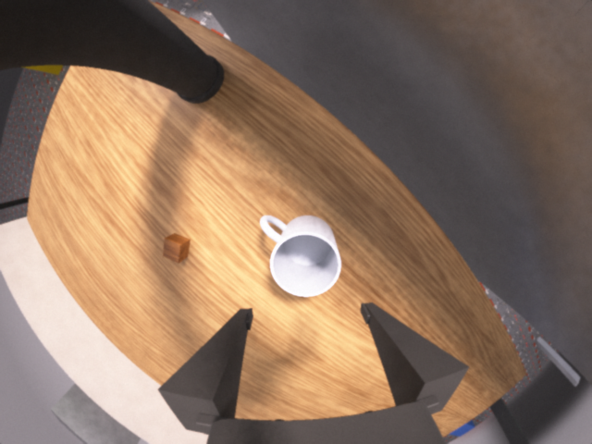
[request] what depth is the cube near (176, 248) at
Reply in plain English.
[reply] Roughly 0.357m from the viewpoint.
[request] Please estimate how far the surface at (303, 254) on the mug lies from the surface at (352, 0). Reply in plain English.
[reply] Roughly 0.426m in a straight line.
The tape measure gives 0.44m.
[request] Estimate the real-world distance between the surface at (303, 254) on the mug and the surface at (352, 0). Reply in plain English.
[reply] It comes to 0.44m.
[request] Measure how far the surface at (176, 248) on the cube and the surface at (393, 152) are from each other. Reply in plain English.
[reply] Straight line: 0.769m.
